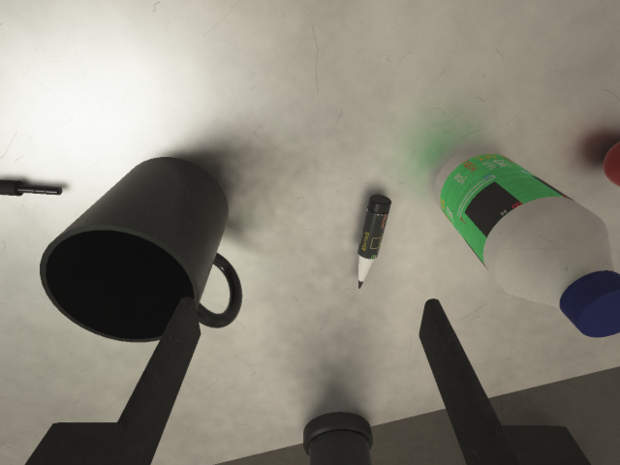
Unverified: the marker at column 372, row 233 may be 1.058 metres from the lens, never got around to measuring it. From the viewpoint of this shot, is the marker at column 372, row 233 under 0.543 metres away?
Yes.
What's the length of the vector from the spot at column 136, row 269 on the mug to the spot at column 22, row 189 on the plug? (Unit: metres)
0.104
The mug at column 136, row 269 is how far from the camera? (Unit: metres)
0.266
